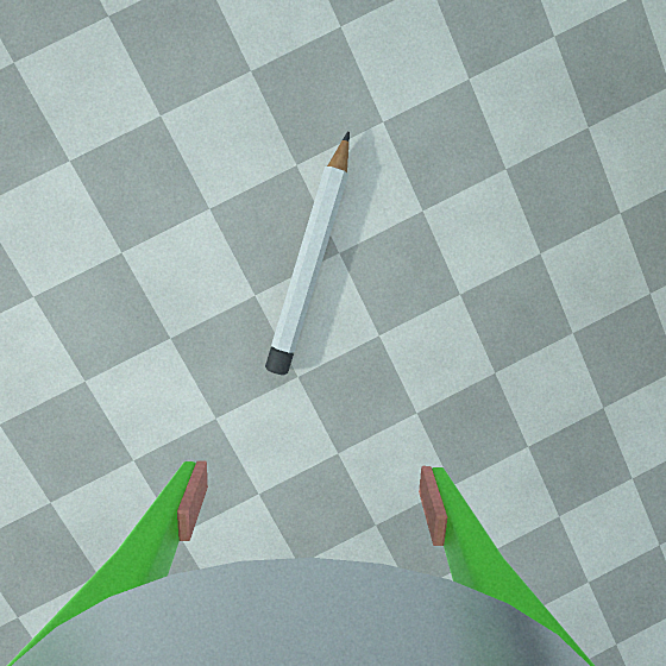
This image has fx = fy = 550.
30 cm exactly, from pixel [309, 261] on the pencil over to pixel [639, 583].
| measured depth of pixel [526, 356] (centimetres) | 32.5 |
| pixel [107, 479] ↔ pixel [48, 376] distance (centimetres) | 6.7 |
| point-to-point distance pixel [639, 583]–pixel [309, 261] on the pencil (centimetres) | 30 |
